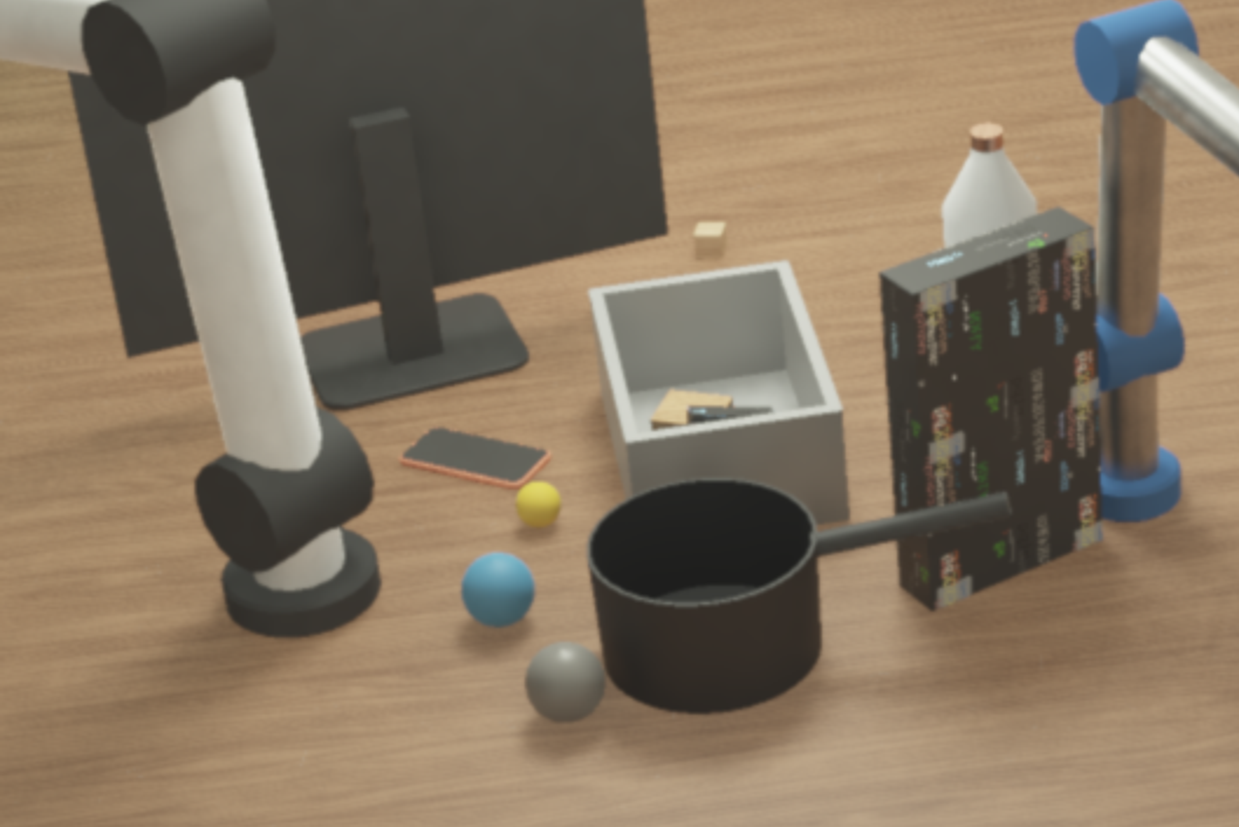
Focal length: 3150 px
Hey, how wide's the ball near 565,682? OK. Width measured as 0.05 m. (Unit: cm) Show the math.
Real size ≈ 5.0 cm (as stated)
So the width is 5.0 cm.
